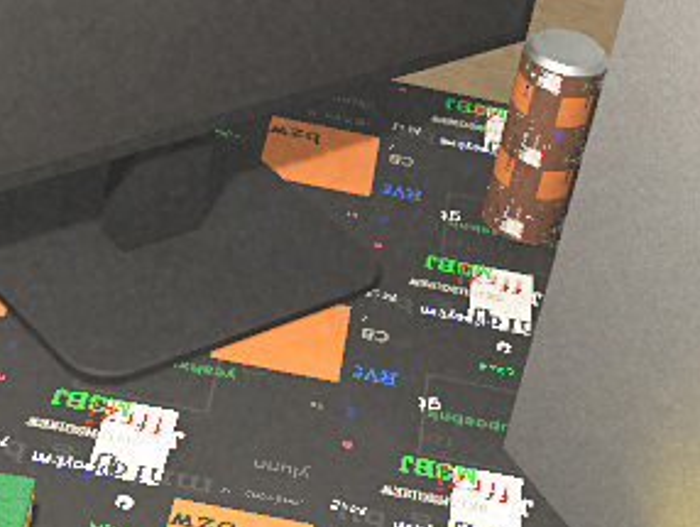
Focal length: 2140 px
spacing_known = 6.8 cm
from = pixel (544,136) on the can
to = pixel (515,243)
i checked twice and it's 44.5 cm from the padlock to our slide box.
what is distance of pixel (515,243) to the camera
Along the camera's viewing axis, pixel (515,243) is 108.7 cm out.
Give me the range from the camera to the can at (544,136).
The z-distance from the camera to the can at (544,136) is 104.5 cm.
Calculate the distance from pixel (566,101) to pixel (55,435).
Taking depth into account, pixel (566,101) and pixel (55,435) are 29.9 cm apart.
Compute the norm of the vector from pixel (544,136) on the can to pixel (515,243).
As the crow flies, pixel (544,136) on the can to pixel (515,243) is 6.8 cm.
